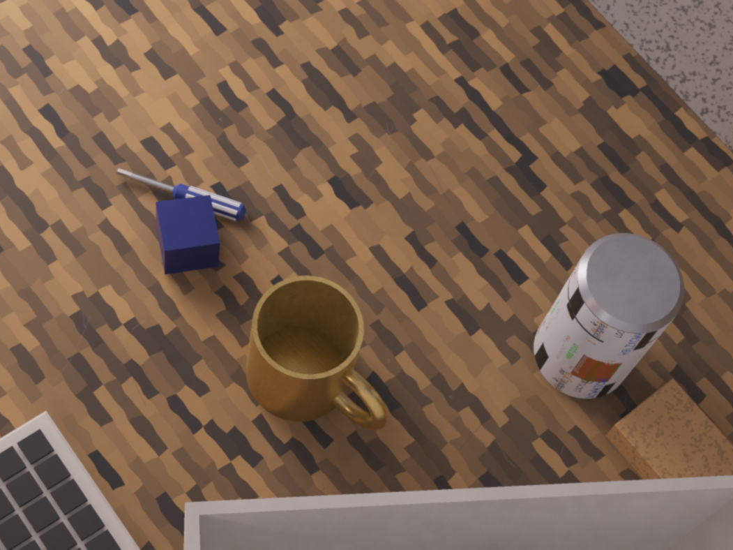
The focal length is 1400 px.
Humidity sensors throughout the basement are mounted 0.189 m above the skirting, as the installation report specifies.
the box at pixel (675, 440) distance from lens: 0.898 m.
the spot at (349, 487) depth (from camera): 0.881 m.
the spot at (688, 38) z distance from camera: 2.063 m.
